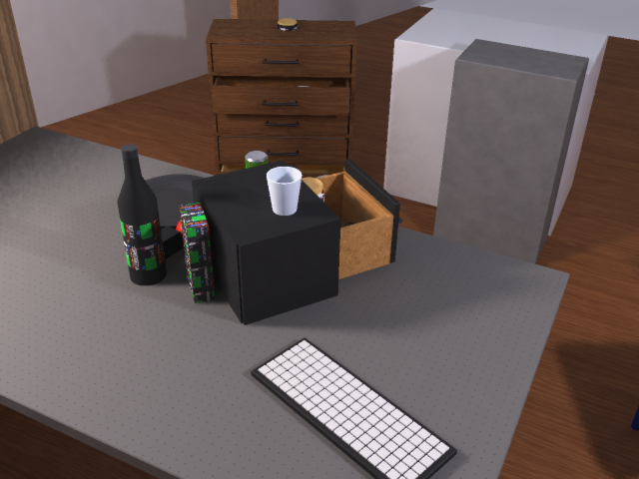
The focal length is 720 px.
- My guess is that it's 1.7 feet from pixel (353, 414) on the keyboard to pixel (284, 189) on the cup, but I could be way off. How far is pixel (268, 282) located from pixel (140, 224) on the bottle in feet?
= 0.9
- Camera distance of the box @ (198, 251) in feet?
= 4.6
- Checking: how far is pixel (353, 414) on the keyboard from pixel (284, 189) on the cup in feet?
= 1.4
